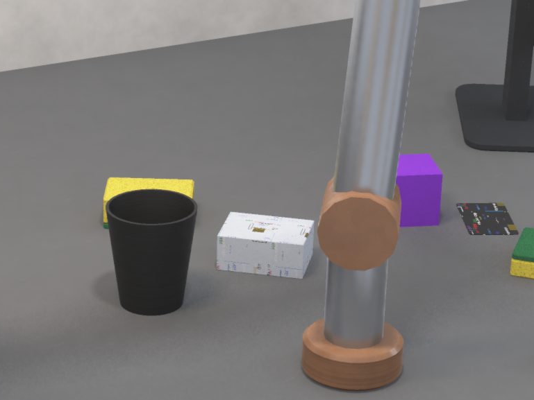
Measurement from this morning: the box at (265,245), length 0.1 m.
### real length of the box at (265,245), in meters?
0.1

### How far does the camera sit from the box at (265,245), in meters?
1.82

